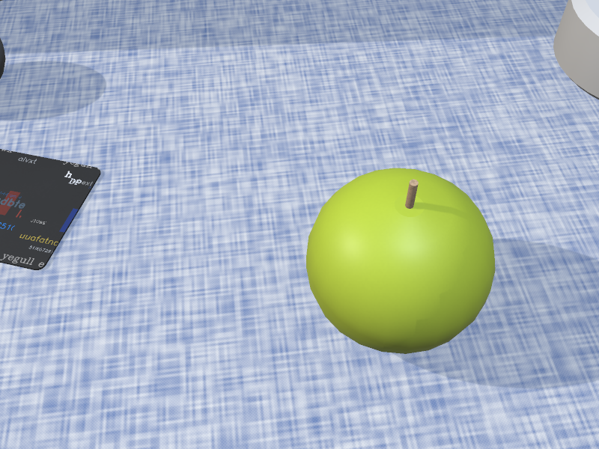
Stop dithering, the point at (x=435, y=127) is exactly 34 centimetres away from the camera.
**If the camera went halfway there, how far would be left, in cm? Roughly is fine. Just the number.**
17

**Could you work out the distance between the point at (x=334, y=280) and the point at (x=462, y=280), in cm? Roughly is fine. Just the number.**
4

